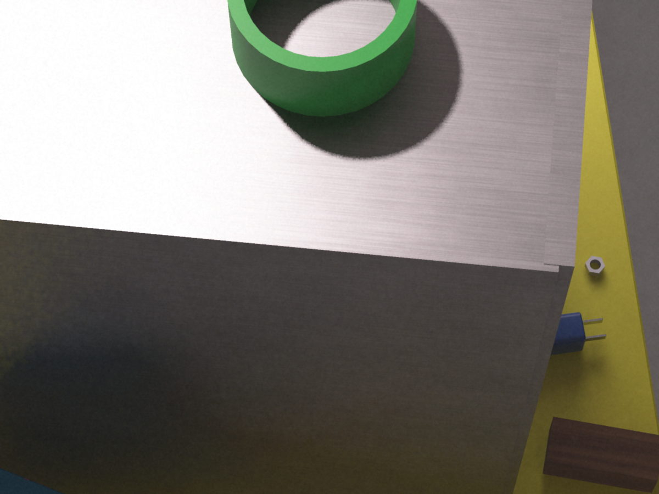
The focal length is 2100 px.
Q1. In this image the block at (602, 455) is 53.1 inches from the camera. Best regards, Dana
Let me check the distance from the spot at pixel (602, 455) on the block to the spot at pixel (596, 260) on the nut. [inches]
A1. Roughly 5.8 inches

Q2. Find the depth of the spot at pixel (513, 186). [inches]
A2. Roughly 36.1 inches

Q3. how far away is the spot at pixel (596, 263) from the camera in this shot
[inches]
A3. Roughly 56.3 inches

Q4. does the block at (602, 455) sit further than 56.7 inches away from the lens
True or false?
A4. False

